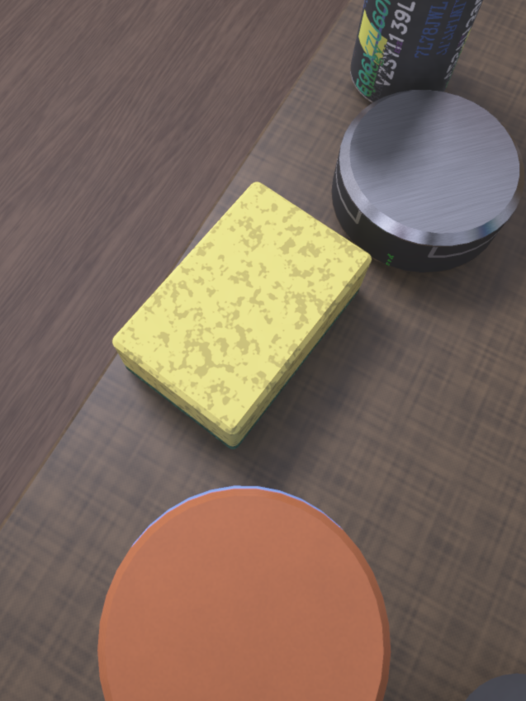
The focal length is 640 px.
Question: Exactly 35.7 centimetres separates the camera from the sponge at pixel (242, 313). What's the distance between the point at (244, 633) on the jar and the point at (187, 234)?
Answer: 127.3 centimetres

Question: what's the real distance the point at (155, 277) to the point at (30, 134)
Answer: 48.6 centimetres

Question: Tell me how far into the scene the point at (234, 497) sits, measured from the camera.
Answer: 20.6 centimetres

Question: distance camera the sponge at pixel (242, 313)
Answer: 35.7 centimetres

